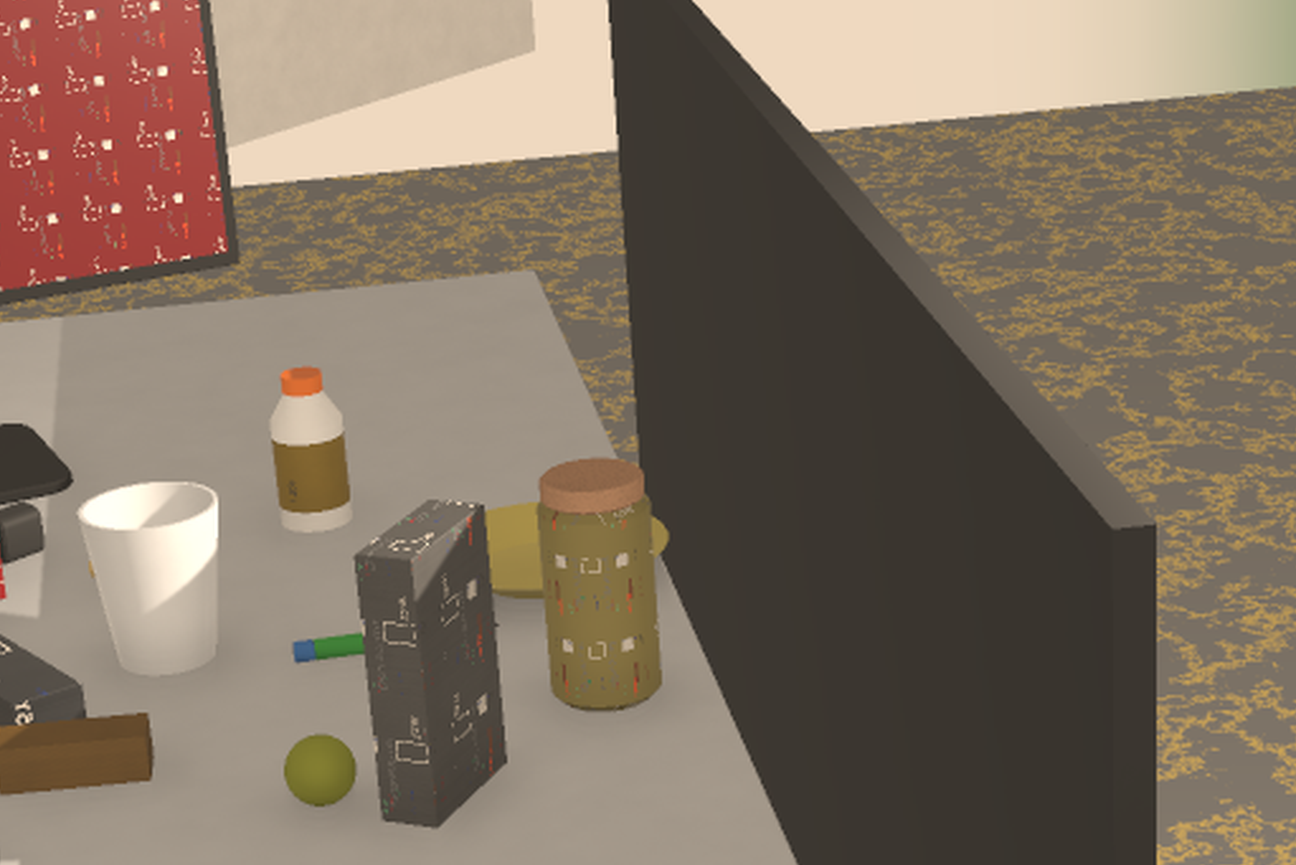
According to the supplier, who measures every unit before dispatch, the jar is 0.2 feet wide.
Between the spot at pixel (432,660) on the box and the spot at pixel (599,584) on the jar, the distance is 0.5 feet.
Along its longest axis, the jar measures 0.5 feet.
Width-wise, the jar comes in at 0.2 feet.
